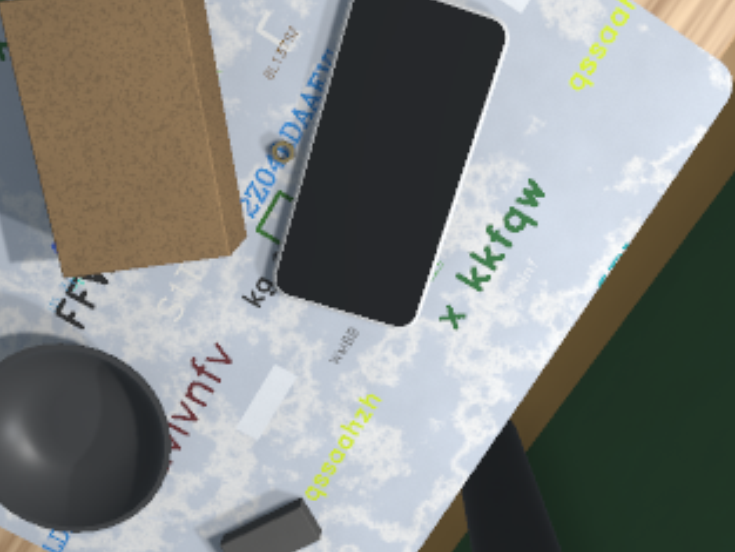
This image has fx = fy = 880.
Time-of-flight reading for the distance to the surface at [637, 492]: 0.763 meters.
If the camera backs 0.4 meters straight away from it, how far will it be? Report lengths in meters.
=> 1.163 meters
